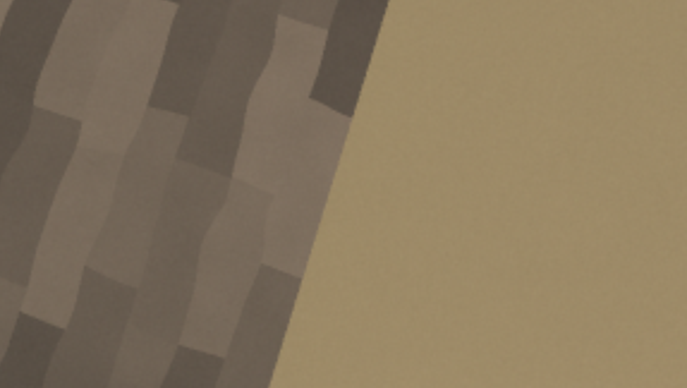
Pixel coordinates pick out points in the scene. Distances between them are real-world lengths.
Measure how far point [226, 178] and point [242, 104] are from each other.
About 2.7cm.
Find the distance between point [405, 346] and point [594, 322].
About 6.6cm.
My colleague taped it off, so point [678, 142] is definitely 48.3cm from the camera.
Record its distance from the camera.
48.3cm.
